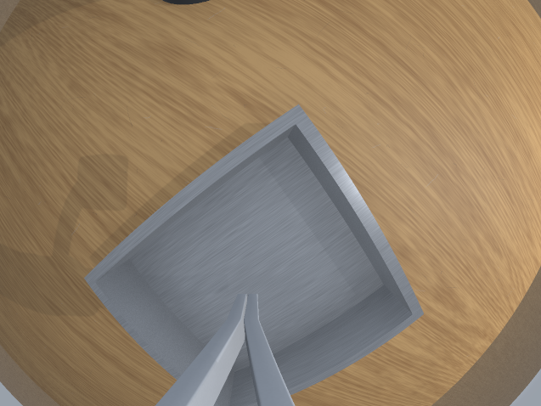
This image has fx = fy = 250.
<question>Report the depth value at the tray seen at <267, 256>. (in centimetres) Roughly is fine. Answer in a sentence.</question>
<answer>Relative to the camera, the tray seen at <267, 256> sits at a depth of 17 centimeters.</answer>
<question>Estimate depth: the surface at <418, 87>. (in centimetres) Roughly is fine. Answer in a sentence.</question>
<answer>The camera sees the surface at <418, 87> at a depth of 16 centimeters.</answer>
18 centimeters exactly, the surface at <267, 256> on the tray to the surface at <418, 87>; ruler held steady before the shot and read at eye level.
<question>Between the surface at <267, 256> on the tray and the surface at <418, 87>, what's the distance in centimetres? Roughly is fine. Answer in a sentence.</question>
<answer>Measured point to point, the surface at <267, 256> on the tray and the surface at <418, 87> are 18 centimeters apart.</answer>
